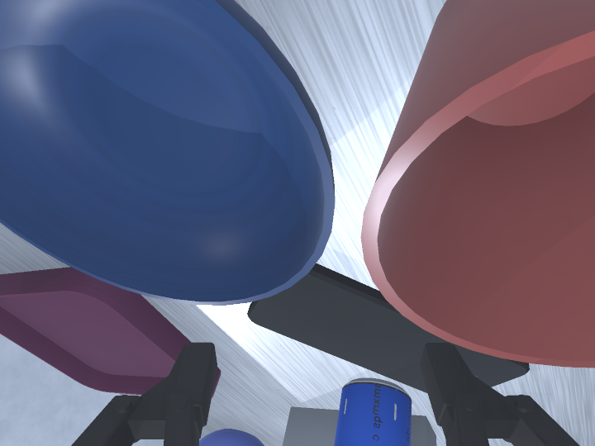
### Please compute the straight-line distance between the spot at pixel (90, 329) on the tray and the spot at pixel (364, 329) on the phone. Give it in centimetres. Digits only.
24.1

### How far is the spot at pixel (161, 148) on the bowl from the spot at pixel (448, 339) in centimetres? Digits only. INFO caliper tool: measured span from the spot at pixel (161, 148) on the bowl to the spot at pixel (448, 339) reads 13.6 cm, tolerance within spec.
13.6

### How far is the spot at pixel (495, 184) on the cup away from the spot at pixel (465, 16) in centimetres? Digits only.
5.6

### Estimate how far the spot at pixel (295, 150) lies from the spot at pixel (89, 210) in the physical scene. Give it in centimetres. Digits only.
10.9

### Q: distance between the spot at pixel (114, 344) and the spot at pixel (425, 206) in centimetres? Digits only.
34

